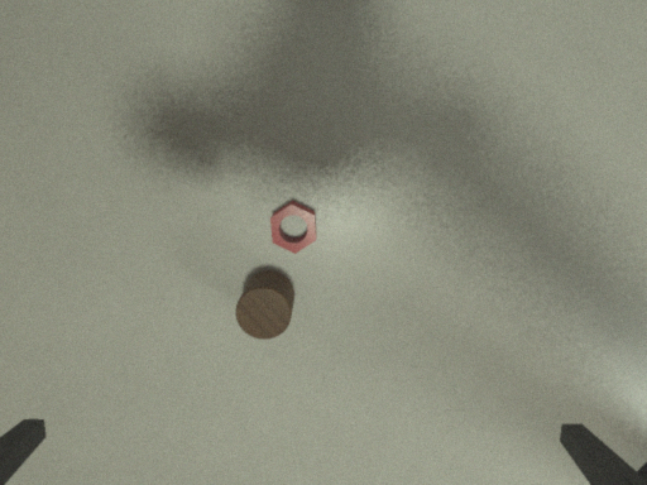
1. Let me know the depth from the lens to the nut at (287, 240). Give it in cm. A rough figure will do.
It's about 31 centimetres away.
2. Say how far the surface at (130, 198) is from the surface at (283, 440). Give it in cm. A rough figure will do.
I'd say 19 centimetres.
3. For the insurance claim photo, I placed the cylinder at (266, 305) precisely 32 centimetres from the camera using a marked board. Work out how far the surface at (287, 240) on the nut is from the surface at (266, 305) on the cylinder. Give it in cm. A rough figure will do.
4 centimetres
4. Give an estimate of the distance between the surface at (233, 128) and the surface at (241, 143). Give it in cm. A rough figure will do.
It comes to 1 centimetre.
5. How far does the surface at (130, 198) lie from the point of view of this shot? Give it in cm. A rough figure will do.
Depth: 34 centimetres.
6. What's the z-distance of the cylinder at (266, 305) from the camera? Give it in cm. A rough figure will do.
I'll go with the given 32 centimetres.
